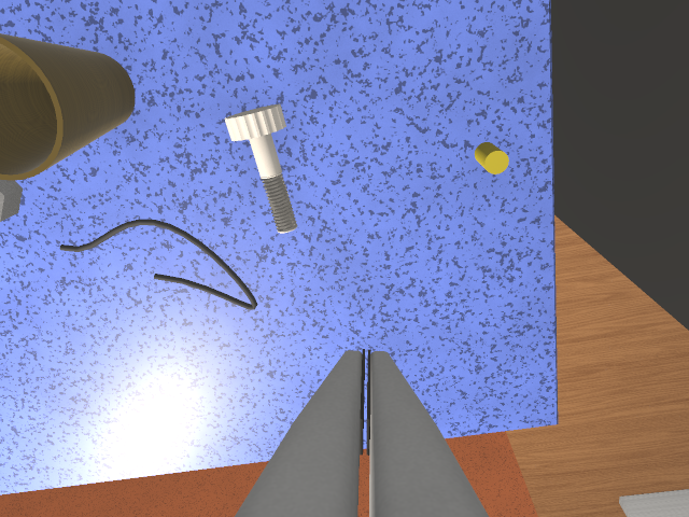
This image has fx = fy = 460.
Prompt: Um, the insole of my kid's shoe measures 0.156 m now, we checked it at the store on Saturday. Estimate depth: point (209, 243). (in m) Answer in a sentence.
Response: The distance between the lens and point (209, 243) is 0.367 m.

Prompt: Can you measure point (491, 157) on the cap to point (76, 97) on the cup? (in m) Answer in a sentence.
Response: The distance from point (491, 157) on the cap to point (76, 97) on the cup is 0.246 m.

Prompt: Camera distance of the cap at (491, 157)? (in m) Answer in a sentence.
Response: Along the camera's viewing axis, the cap at (491, 157) is 0.302 m out.

